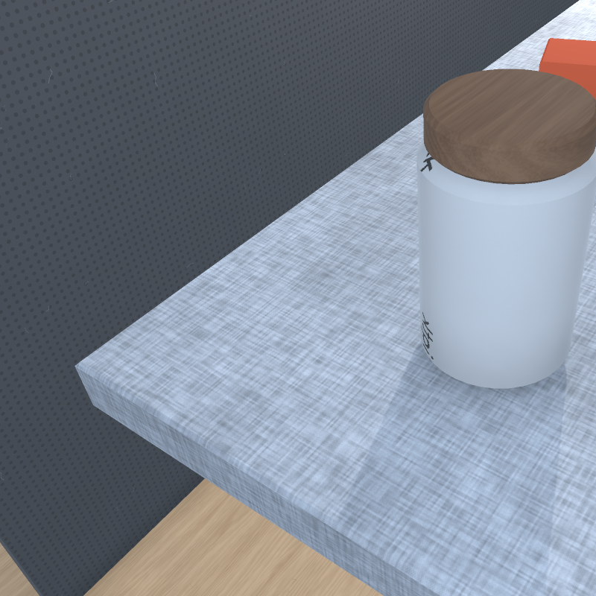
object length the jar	4.7 inches
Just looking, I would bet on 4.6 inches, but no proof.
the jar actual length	4.7 inches
